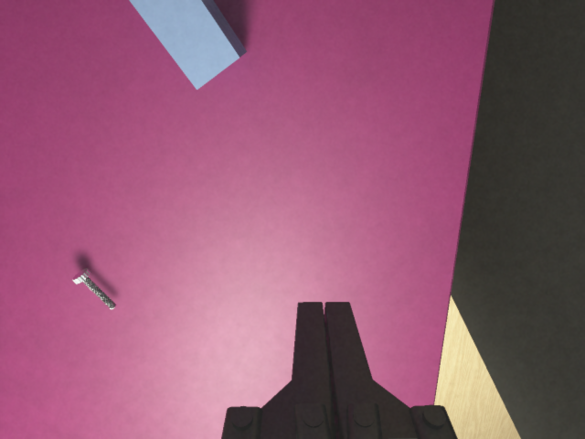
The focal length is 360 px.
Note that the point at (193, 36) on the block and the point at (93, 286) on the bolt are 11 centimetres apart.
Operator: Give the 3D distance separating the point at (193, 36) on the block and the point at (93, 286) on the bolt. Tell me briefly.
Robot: That's given as 11 centimetres.
